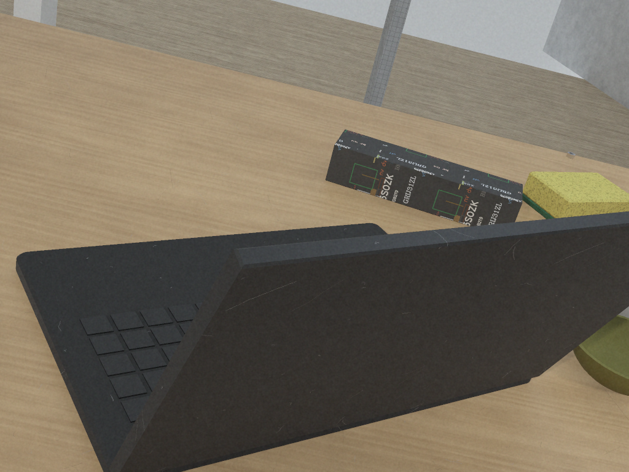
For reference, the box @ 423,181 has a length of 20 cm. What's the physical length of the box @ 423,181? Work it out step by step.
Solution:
True size = 20.0 cm (your figure)
No estimate is needed, so the answer is 20.0 cm.
